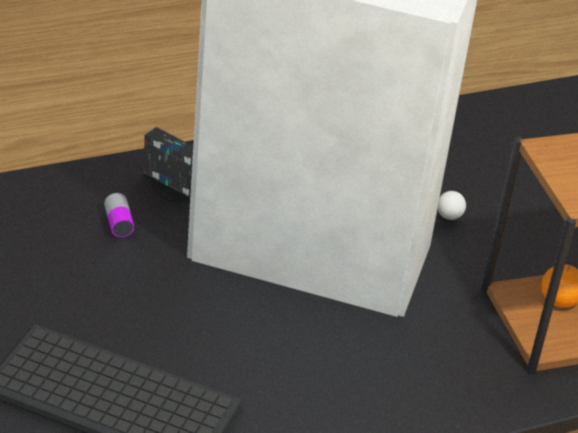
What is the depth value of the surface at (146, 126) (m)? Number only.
3.9
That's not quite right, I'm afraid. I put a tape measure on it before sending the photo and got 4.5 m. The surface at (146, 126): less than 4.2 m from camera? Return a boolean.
false
